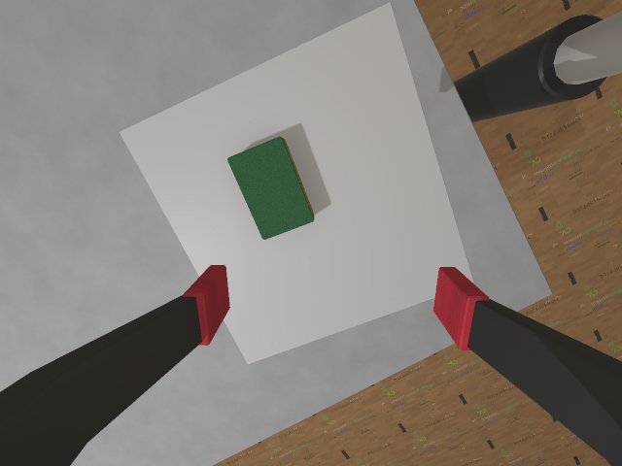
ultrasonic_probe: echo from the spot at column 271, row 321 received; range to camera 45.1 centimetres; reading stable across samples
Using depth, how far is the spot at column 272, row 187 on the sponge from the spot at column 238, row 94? 13 centimetres.
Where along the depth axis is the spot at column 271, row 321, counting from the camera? 45.1 centimetres.
